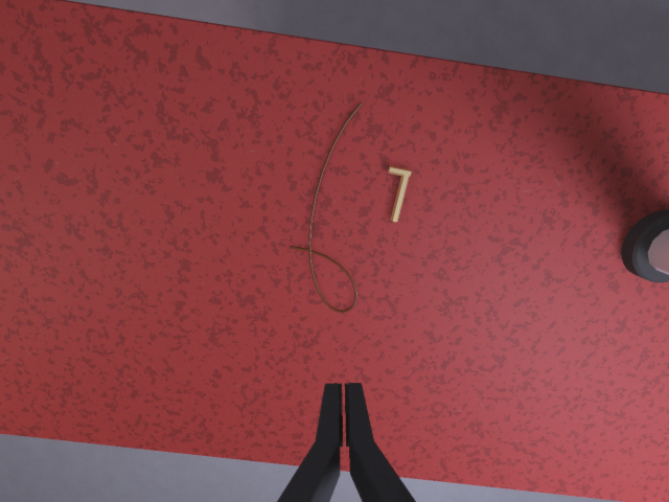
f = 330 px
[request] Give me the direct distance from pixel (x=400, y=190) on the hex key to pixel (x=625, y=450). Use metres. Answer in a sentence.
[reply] It's about 0.556m.
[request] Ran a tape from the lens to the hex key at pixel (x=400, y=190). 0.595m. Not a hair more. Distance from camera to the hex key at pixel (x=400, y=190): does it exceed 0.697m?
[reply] no
